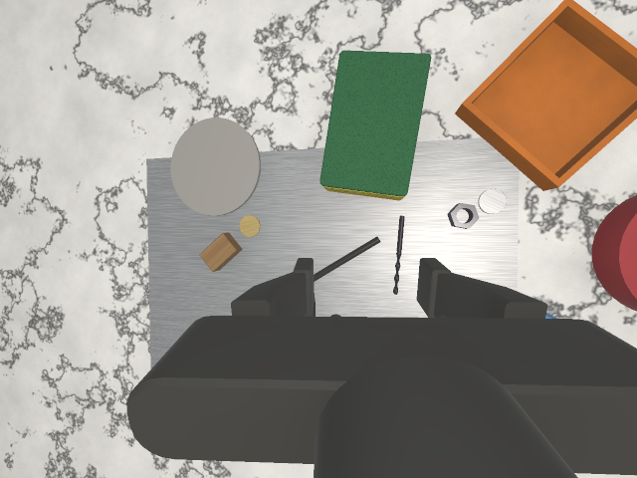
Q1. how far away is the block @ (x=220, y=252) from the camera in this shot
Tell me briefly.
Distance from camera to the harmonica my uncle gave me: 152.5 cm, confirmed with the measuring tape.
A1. 25.6 cm or so.

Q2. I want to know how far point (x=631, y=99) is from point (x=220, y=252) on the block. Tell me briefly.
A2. Estimated: 35.2 cm.

